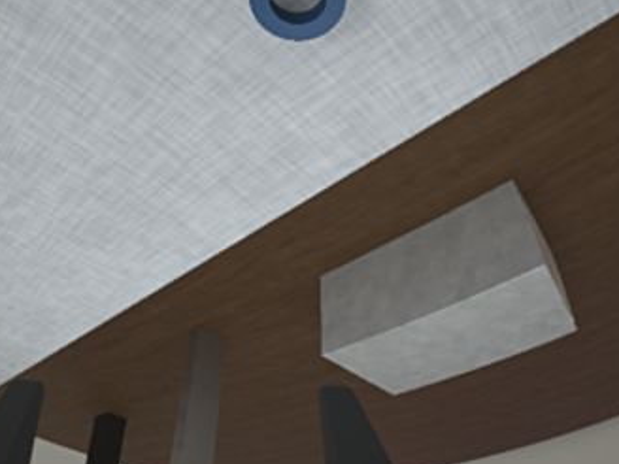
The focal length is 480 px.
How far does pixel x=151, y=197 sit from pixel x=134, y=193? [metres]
0.015

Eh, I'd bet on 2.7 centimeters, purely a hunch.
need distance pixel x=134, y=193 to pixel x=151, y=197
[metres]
0.015

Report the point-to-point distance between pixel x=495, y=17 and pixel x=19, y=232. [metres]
0.451

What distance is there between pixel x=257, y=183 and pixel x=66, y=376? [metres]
2.604

